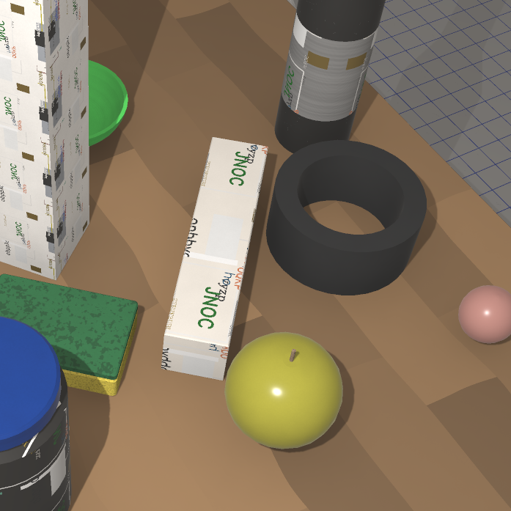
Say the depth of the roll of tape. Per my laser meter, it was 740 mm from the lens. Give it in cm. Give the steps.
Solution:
Distance = 74.0 cm (from the question)
No estimate is needed, so the answer is 74.0 cm.
